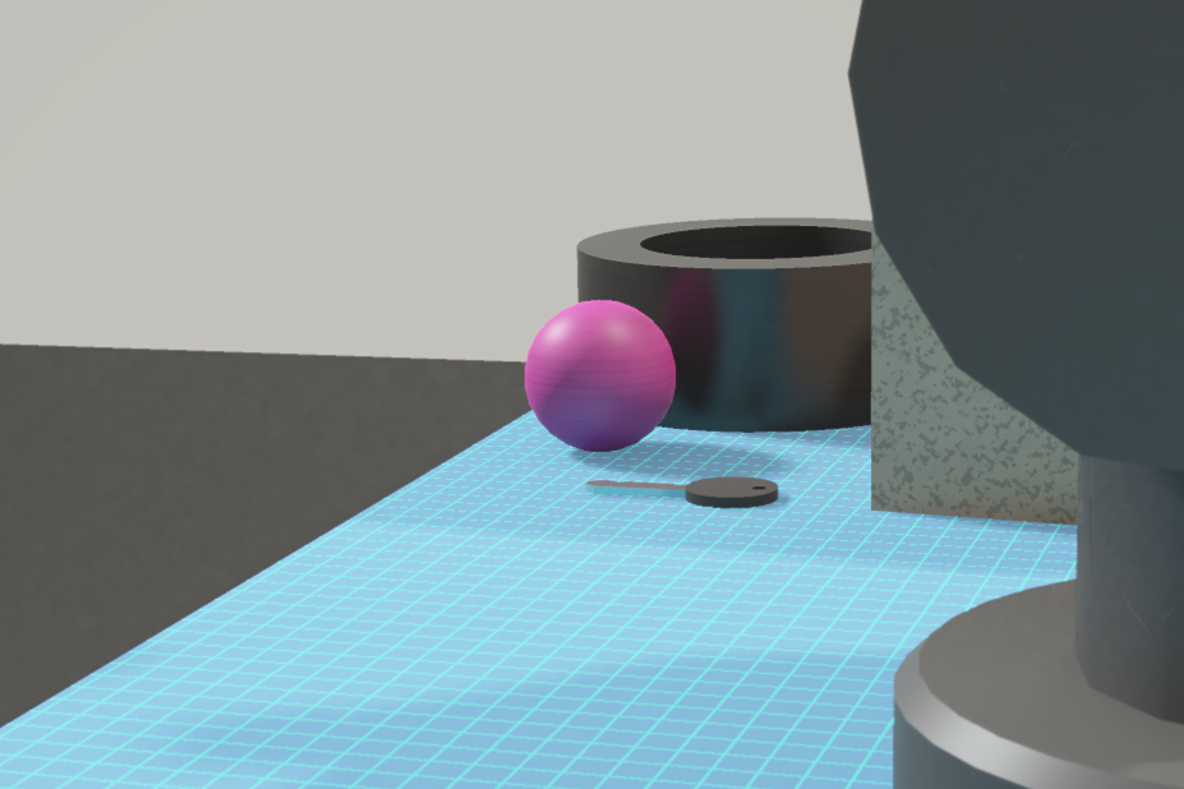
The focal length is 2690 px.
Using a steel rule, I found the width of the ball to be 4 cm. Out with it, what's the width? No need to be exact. 4 cm
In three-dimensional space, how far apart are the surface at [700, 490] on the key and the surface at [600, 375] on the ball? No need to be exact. 5 cm
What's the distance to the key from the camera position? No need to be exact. 67 cm
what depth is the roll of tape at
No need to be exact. 75 cm
